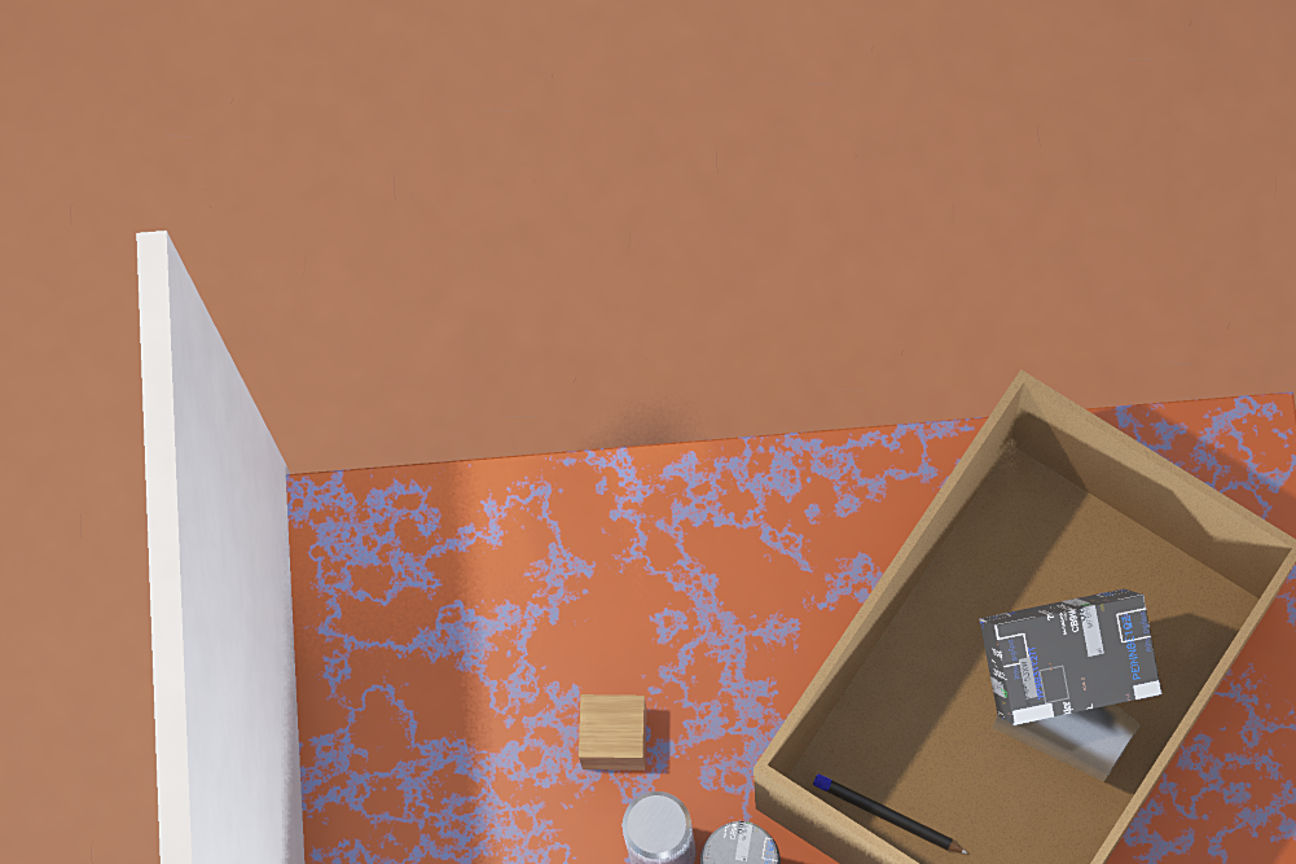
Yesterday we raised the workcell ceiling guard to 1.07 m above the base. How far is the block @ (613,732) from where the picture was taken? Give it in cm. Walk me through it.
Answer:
Real size ≈ 5.2 cm
Opposite edges: (580, 731), (645, 733)
Size in pixels = sqrt((645 - 580)^2 + (733 - 731)^2) = 65 px
Focal length ≈ 3330 px
Depth = focal length * real size / size in pixels = 3330 * 5.2 / 65 = 266.4 cm
